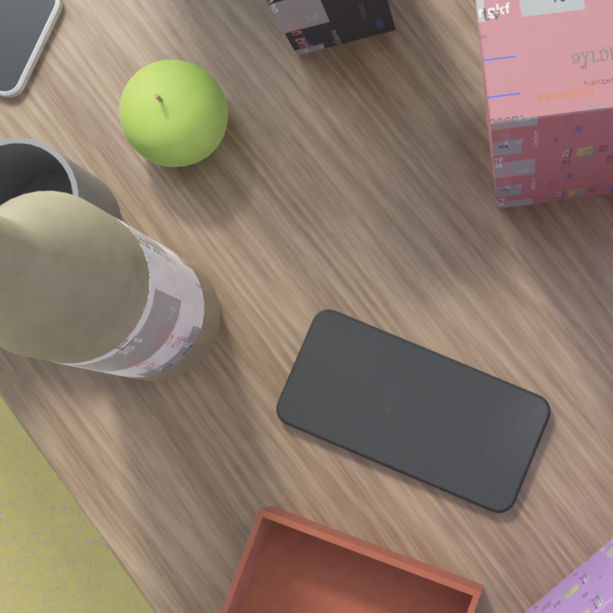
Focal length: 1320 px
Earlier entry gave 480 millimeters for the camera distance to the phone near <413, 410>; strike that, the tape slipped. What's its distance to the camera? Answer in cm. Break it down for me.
Physical size ≈ 7.1 cm
Edge pixels: (389, 467), (437, 353)
Size in the image = sqrt((437 - 389)^2 + (467 - 353)^2) = 124 px
Depth = focal length * physical size / size in the image = 1320 * 7.1 / 124 = 75.6 cm
